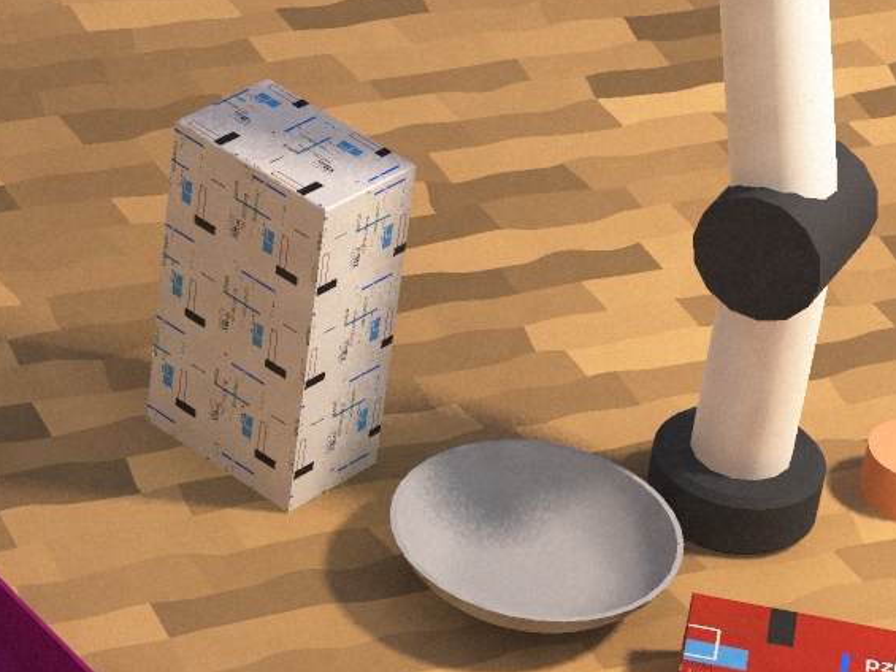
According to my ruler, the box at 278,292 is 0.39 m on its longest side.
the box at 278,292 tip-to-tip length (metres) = 0.39
